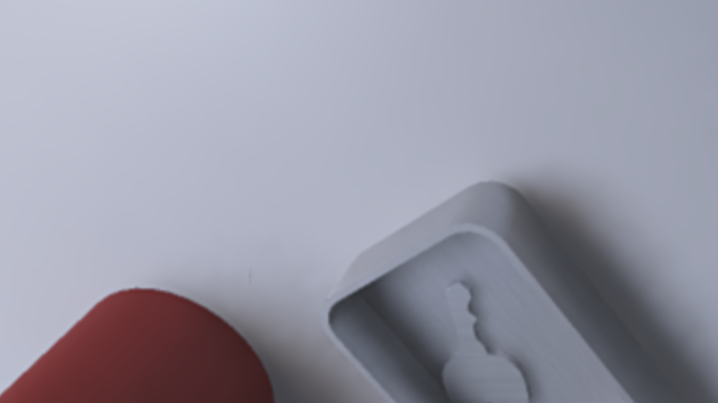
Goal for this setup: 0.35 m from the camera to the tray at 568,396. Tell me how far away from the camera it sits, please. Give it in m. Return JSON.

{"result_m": 0.262}

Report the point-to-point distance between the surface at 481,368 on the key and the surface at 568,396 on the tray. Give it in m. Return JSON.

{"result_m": 0.027}

